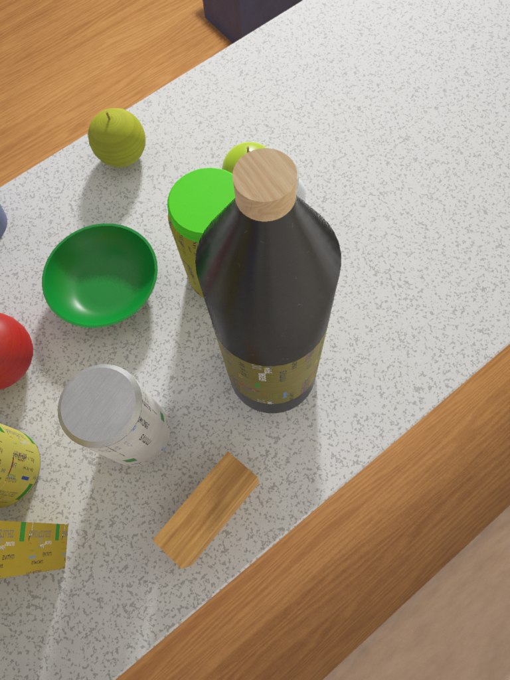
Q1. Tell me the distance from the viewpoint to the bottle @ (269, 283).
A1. 28.3 centimeters

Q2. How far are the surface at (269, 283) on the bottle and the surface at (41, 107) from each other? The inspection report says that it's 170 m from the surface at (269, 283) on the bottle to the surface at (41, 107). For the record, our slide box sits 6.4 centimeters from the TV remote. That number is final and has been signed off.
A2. I think there's been a mix-up: it looks like 166.1 centimeters, not 170 m.

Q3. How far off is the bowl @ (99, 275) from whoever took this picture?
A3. 57.8 centimeters

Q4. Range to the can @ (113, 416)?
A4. 40.2 centimeters

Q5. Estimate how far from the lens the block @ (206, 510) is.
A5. 44.2 centimeters

